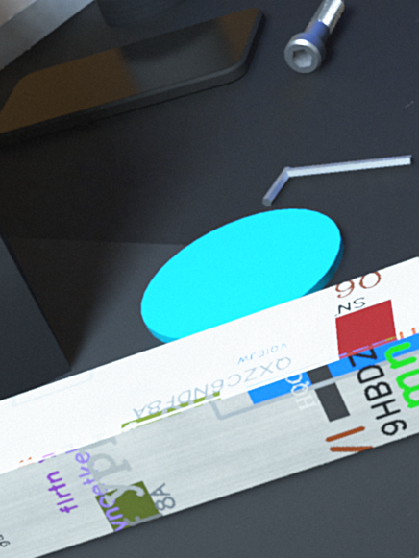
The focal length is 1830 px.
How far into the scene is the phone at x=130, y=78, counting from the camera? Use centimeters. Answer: ~93.8cm.
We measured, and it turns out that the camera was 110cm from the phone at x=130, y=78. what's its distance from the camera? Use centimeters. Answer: 110cm.
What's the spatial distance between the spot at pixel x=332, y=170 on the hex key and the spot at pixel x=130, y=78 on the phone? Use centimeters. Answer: ~22.8cm.
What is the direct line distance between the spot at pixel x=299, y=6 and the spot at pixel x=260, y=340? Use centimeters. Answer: ~43.8cm.
